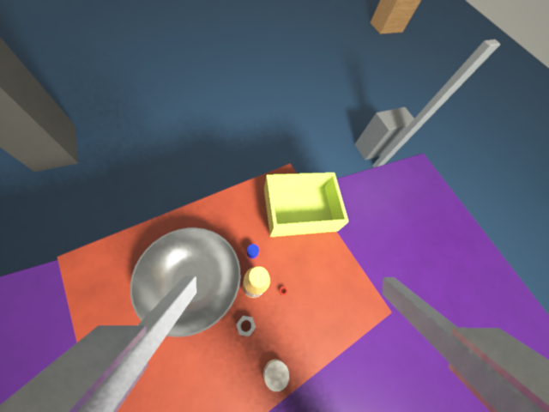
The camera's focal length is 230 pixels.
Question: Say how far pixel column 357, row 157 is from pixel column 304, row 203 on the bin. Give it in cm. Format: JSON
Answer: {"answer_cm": 139}

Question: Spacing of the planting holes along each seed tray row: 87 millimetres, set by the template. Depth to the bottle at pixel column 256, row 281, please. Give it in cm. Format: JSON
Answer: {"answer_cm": 35.9}

